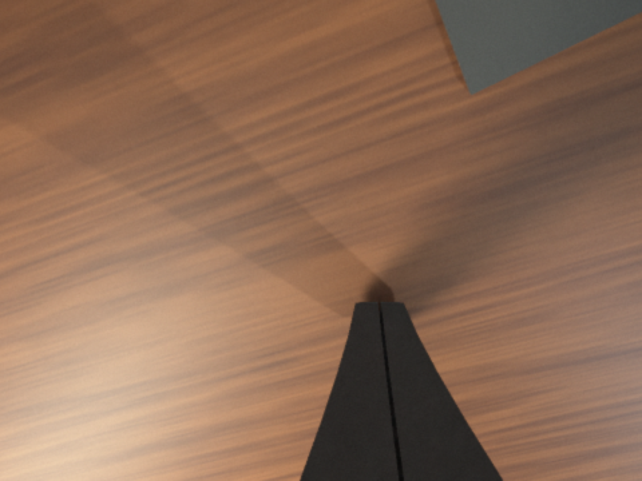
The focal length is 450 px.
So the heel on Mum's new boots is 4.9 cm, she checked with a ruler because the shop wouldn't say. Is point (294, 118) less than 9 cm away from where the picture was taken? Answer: No
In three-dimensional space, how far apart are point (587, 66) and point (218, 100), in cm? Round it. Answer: About 9 cm
